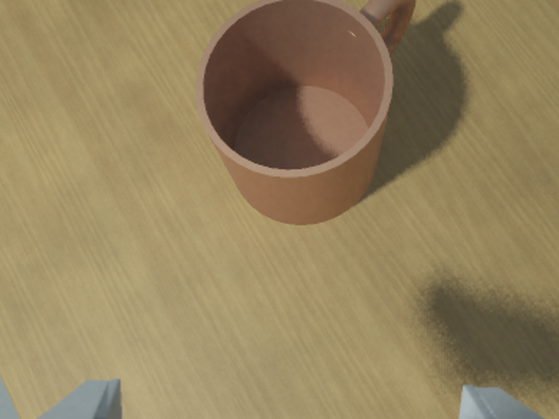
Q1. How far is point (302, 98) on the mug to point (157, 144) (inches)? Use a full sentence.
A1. From point (302, 98) on the mug to point (157, 144) it is 3 inches.

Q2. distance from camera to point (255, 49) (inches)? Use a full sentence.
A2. Relative to the camera, point (255, 49) sits at a depth of 12 inches.

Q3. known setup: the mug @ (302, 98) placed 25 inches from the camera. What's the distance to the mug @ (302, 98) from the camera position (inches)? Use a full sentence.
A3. The depth of the mug @ (302, 98) is 25 inches.

